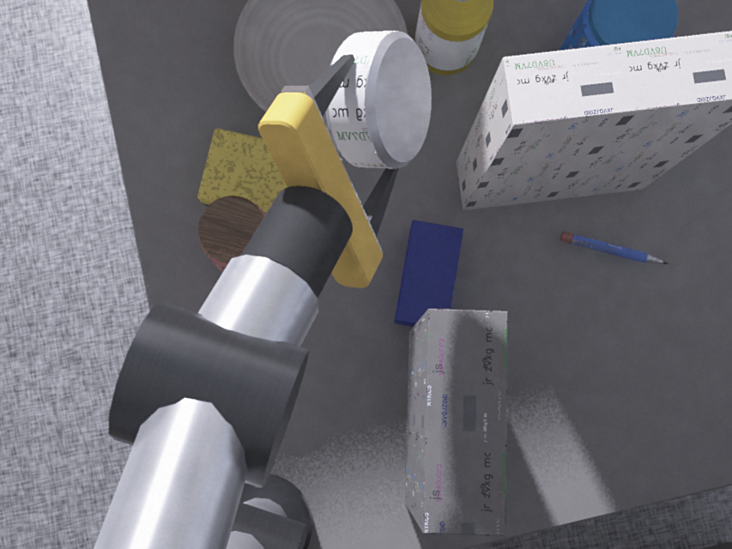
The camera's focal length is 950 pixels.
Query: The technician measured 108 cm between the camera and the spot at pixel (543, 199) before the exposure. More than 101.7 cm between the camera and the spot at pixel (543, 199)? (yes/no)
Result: Yes.
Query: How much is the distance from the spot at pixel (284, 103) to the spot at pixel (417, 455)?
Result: I get 41.9 cm.
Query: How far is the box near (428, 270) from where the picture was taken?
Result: 103.8 cm.
